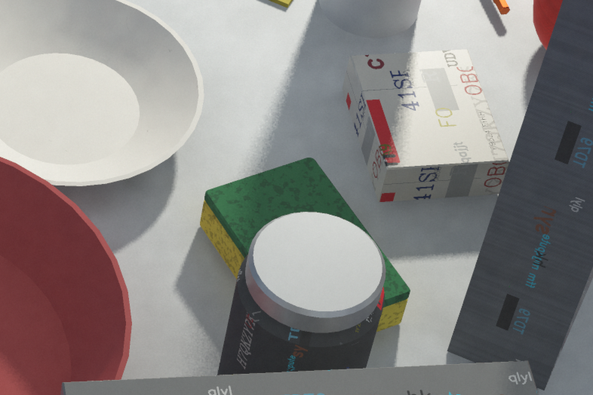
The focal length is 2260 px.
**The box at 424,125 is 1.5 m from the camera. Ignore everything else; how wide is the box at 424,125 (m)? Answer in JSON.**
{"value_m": 0.09}

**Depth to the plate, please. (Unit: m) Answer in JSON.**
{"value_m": 1.54}

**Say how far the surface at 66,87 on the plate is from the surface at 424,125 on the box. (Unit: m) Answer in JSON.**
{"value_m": 0.24}

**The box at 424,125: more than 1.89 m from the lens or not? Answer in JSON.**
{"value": false}

